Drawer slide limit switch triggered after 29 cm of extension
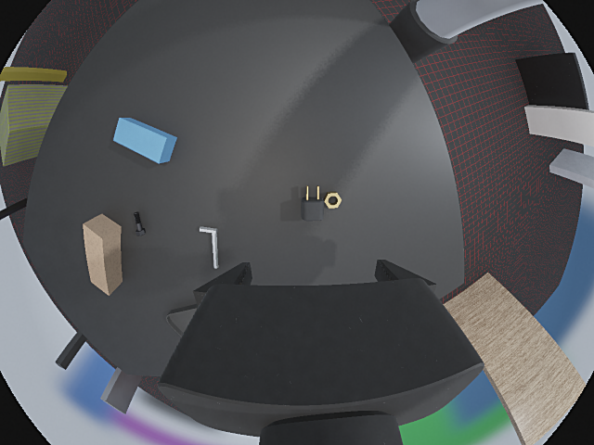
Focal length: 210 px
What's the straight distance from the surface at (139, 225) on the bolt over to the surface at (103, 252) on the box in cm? approximately 9.1 cm
